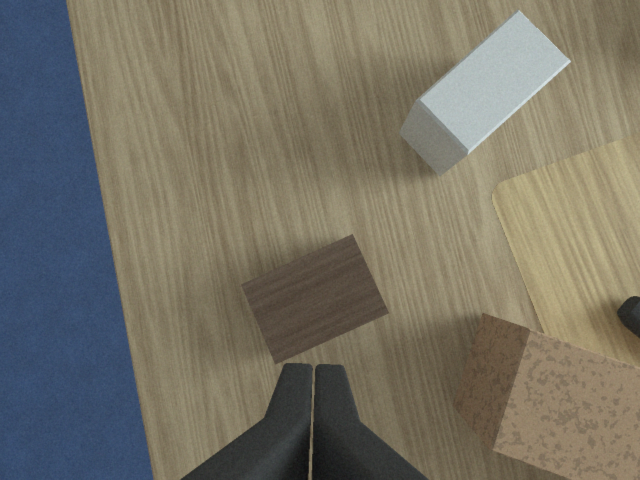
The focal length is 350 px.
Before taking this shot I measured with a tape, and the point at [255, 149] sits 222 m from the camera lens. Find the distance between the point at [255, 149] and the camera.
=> About 222 millimetres, going by the photo. Is 222 m a typo?
